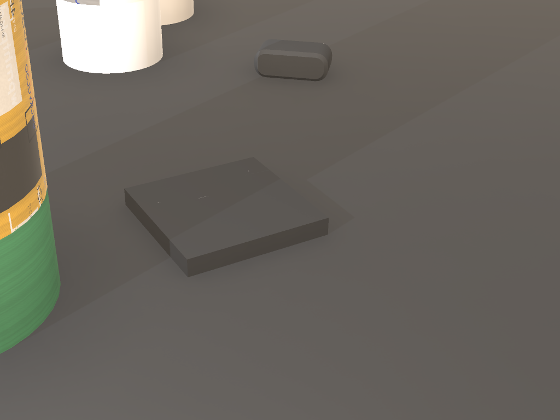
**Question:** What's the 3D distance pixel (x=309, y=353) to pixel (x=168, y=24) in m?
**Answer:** 0.351 metres

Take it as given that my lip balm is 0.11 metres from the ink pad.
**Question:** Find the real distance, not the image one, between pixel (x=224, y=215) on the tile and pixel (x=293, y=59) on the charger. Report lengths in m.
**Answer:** 0.169 metres

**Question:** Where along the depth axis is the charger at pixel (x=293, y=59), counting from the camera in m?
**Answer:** 0.479 metres

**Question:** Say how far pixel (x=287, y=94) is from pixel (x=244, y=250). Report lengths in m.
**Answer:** 0.168 metres

